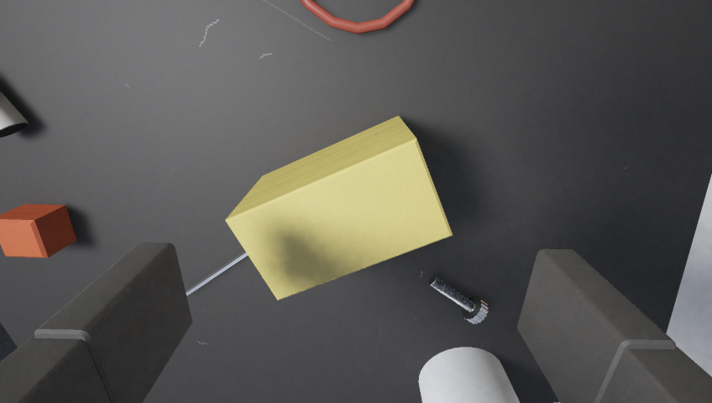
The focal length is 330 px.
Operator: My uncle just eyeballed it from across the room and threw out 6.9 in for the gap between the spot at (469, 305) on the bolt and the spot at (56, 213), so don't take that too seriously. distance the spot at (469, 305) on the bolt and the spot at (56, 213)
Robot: 8.4 in
